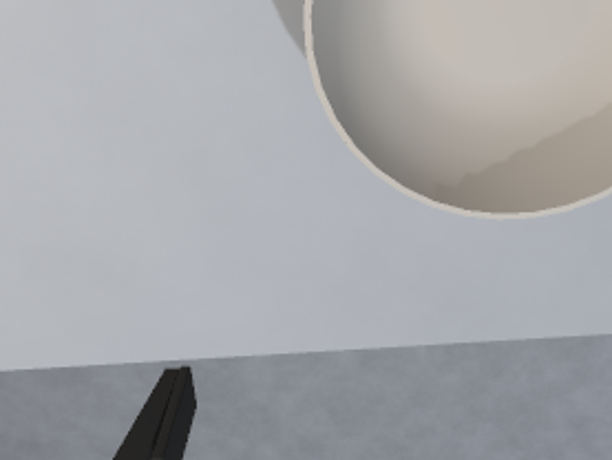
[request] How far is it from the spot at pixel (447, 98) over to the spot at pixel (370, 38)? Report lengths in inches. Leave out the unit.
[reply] 1.9
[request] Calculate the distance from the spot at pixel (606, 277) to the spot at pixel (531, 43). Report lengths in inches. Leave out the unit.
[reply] 5.5
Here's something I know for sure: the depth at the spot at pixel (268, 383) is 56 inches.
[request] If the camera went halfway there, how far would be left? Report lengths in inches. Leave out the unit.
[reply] 28
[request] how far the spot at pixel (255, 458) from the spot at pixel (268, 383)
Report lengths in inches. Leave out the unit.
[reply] 7.2
